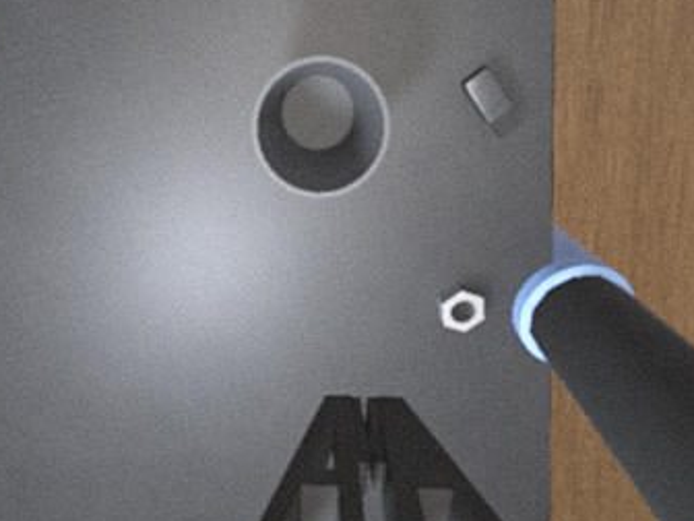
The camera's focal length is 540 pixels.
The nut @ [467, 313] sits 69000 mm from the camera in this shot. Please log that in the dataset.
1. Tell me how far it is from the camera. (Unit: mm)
That 69000 mm doesn't fit this picture. I'd estimate 453 mm.
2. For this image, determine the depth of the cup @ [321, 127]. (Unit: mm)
388 mm
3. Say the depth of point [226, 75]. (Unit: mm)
374 mm
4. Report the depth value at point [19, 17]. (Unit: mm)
349 mm
